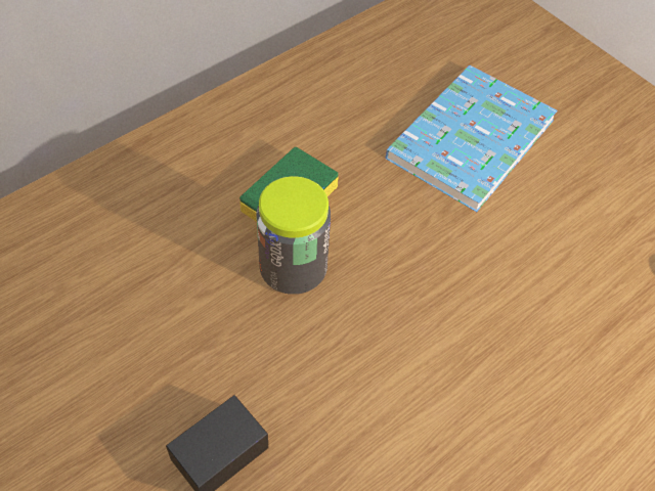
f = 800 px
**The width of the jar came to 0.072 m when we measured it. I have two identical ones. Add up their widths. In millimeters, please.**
It works out to 144 mm.

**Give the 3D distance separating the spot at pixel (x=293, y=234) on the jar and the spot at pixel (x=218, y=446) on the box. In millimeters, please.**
Straight line: 214 mm.

